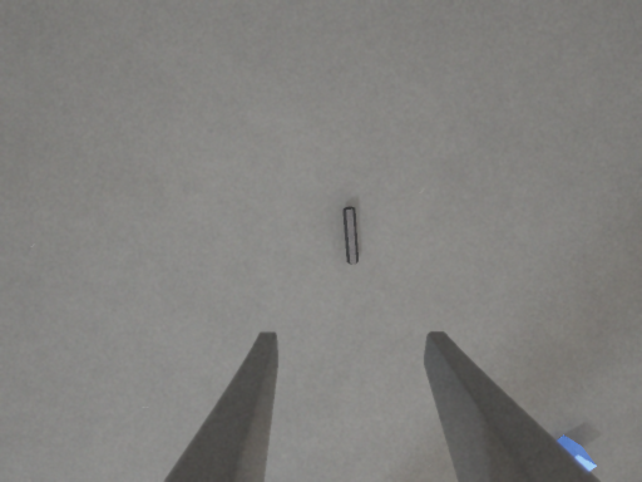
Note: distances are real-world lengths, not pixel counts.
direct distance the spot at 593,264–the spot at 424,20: 227 mm
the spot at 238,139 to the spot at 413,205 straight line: 133 mm
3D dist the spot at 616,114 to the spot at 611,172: 40 mm
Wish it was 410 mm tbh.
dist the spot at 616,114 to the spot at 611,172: 40 mm
